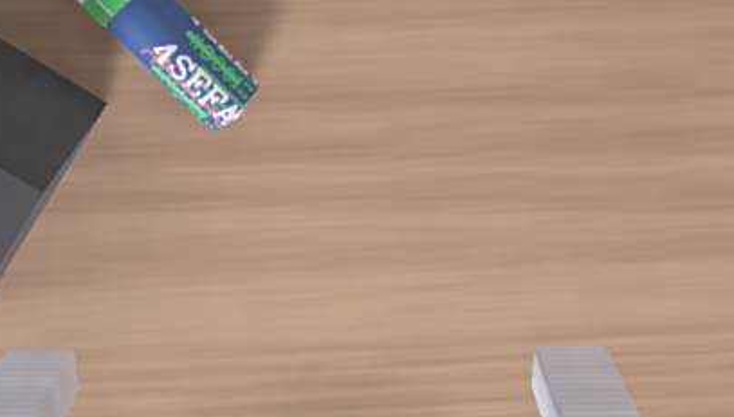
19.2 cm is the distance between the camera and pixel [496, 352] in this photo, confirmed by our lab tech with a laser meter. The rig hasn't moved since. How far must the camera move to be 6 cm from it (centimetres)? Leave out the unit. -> 13.2
